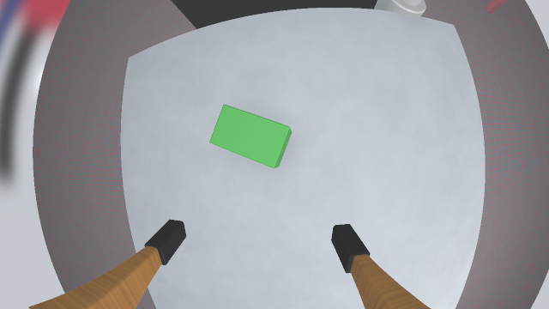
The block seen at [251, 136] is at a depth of 21.8 cm.
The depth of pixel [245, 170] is 27.3 cm.
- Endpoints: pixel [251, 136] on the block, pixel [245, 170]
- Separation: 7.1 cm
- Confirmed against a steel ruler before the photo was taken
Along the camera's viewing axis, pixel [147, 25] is 109.3 cm out.
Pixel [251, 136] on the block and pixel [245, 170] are 7.1 cm apart.
